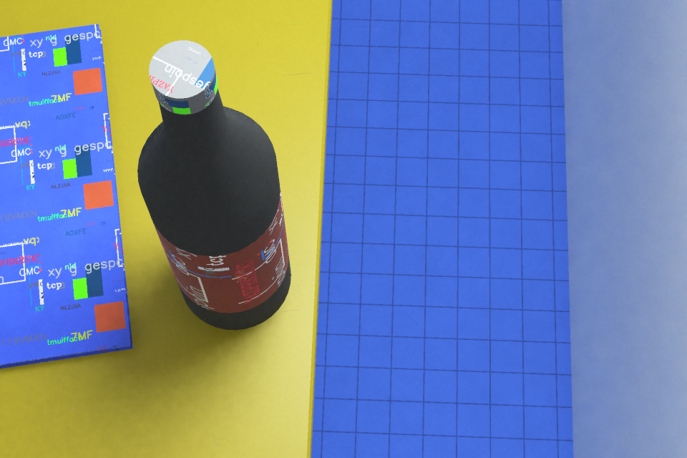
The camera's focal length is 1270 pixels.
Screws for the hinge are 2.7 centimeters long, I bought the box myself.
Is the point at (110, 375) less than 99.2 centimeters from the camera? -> Yes.
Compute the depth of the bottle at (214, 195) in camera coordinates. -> 65.8 centimeters, roughly.
